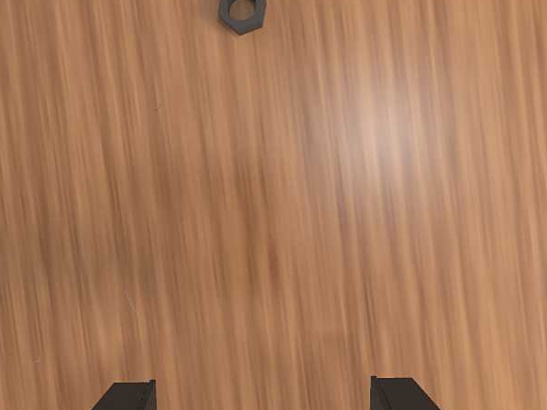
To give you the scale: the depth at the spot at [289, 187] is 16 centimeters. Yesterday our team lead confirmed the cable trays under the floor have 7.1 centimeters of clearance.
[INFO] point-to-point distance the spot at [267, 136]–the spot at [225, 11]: 4 centimeters.
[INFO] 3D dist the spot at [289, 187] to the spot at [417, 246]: 4 centimeters.
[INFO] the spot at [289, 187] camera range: 16 centimeters.
